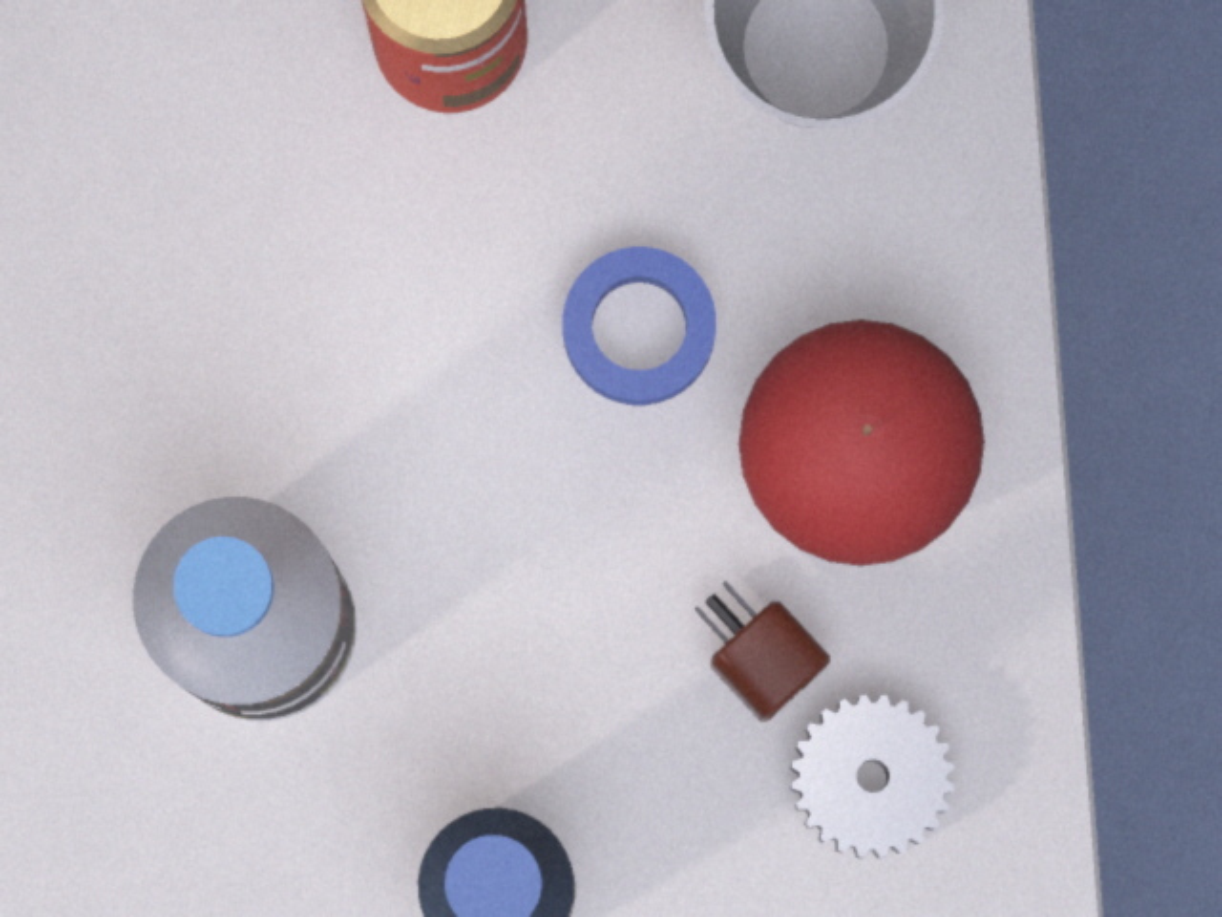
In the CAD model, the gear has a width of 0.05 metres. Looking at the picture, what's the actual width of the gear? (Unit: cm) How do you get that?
Physical size = 5.0 cm (as stated)
Answer: 5.0 cm
